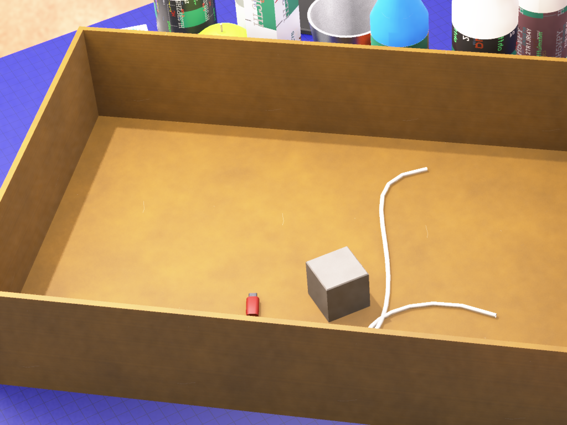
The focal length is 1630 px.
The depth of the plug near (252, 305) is 1.56 metres.
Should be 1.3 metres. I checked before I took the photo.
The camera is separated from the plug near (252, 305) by 1.3 metres.
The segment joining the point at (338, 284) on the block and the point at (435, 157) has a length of 0.21 metres.
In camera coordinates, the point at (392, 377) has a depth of 1.17 metres.
